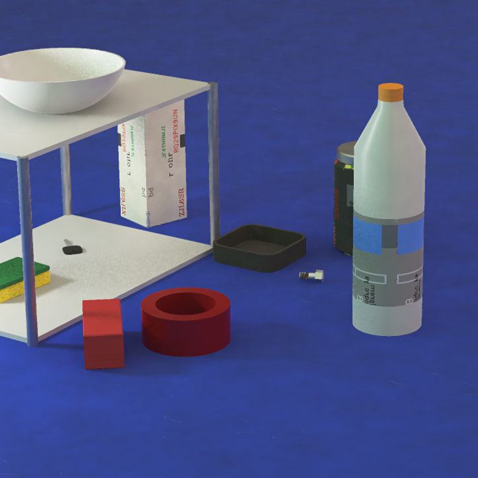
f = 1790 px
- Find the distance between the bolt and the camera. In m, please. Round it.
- ~2.4 m.
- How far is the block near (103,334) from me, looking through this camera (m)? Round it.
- ~2.1 m.
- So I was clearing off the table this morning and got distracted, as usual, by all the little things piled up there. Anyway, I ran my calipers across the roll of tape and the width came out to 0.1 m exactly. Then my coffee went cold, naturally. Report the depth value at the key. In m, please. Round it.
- ~2.3 m.
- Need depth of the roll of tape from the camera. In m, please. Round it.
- ~2 m.
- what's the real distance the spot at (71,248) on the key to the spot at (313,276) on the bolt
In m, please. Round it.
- ~0.3 m.
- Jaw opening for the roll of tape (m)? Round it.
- 0.1 m.
